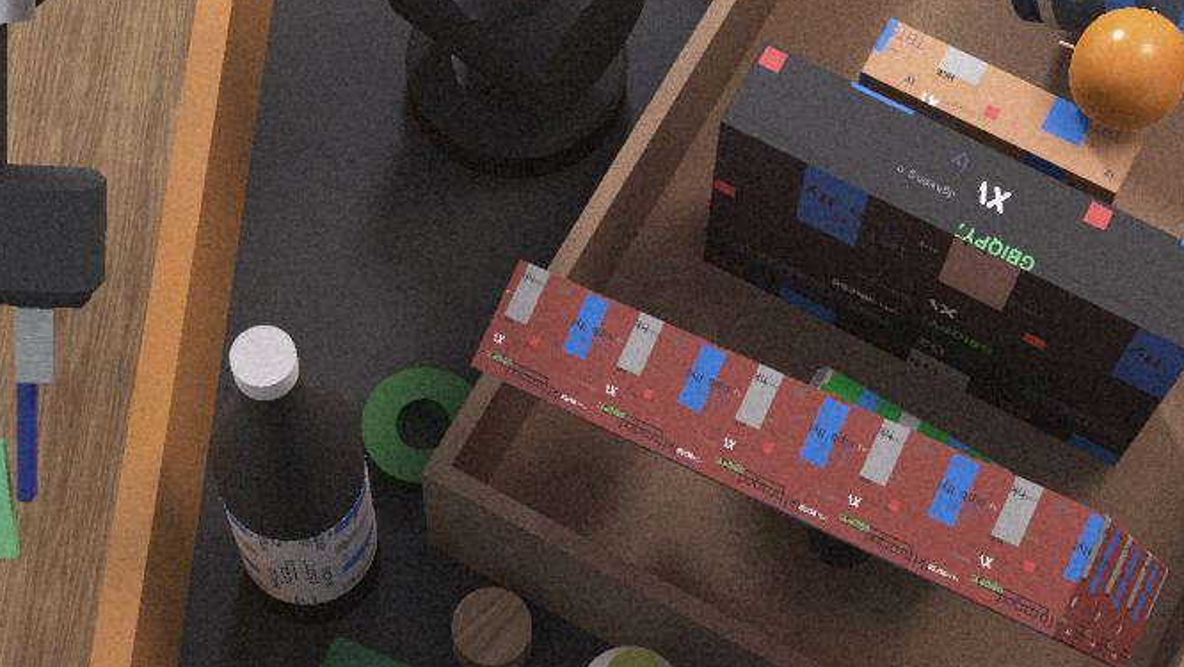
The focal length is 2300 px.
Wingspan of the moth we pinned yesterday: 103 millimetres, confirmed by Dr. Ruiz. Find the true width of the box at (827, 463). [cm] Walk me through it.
Depth ≈ 102.5 cm
Opposite edges: (797, 518), (850, 403)
Size in pixels = √((850 - 797)² + (518 - 403)²) = 127 px
True size = depth · size in pixels / focal length = 102.5 · 127 / 2300 = 5.7 cm
